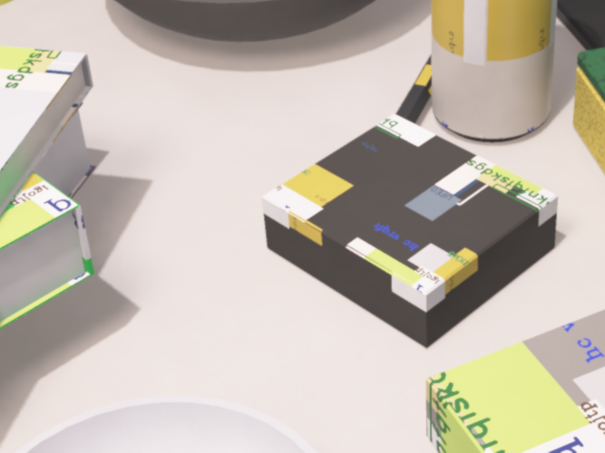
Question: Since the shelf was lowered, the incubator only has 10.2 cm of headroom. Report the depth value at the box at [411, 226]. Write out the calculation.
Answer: Real span: about 9.0 cm
Endpoints: (317, 162), (509, 283)
Span in pixels = sqrt((509 - 317)^2 + (283 - 162)^2) = 227 px
Focal length: about 1310 px
Distance from the camera = focal length * real span / span in pixels = 1310 * 9.0 / 227 = 51.9 cm
